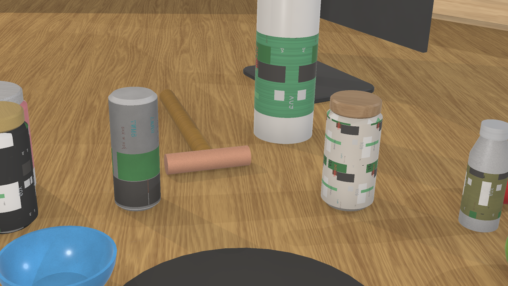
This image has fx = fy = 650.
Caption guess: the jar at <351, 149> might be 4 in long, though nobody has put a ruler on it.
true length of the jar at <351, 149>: 5 in
